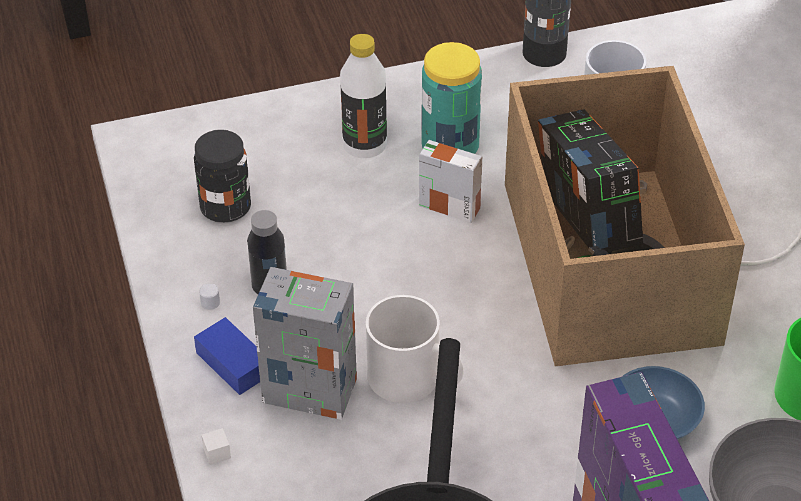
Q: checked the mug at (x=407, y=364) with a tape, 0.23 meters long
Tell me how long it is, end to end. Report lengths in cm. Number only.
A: 23
